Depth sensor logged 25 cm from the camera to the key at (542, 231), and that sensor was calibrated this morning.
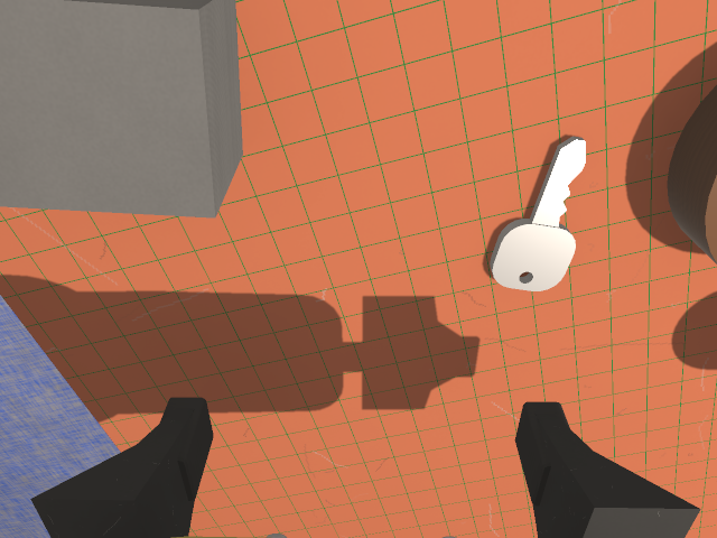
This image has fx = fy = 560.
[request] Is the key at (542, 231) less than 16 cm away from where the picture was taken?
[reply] No
